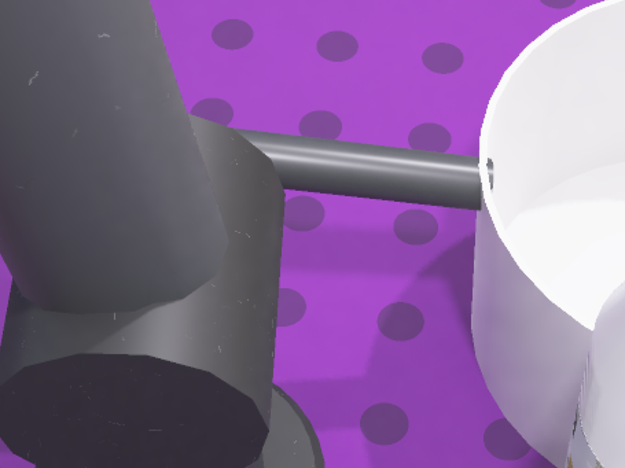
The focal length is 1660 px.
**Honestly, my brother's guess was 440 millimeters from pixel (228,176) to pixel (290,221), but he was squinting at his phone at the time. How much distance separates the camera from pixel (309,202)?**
It's roughly 794 millimeters from the lens.

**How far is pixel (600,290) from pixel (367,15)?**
They're about 206 millimeters apart.

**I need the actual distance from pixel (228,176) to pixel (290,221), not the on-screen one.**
About 232 millimeters, straight-line.

